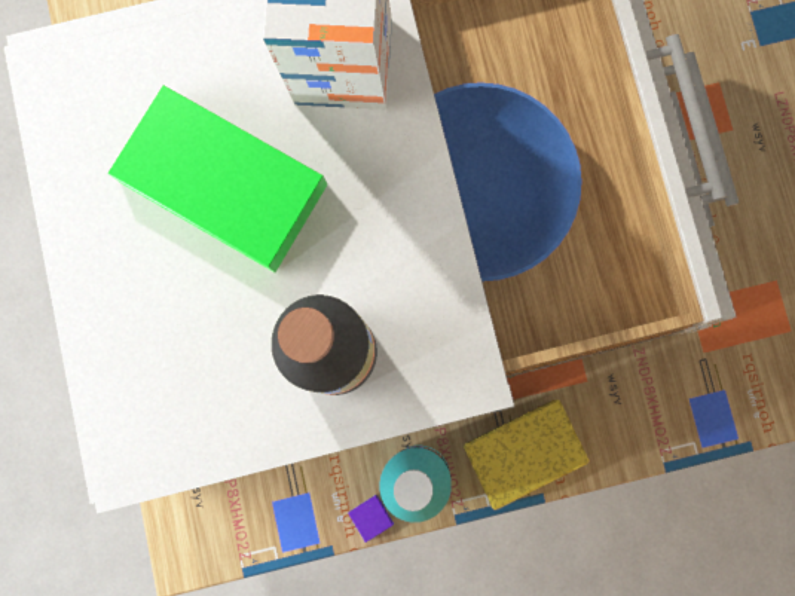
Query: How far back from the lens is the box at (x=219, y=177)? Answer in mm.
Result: 1021
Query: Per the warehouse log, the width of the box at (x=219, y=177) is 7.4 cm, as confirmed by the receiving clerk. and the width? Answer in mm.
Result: 74
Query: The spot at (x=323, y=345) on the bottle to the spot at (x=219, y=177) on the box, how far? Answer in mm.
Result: 245
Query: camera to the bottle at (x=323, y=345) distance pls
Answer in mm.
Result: 809
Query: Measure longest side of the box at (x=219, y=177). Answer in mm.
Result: 138
